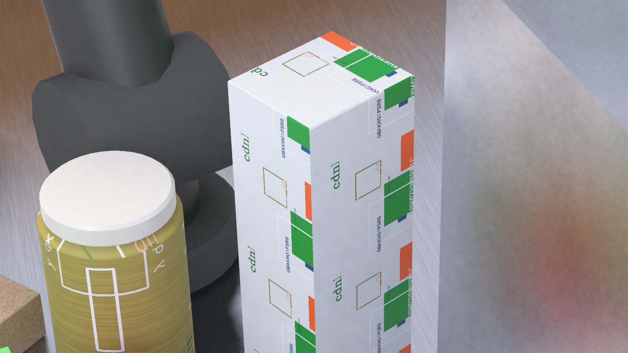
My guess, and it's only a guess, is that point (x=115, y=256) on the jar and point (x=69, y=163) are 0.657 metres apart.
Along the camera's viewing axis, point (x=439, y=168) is 1.216 metres out.
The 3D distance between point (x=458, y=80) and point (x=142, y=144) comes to 0.312 metres.
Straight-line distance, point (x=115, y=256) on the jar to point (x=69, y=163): 0.076 metres.
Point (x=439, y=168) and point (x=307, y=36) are 0.216 metres apart.
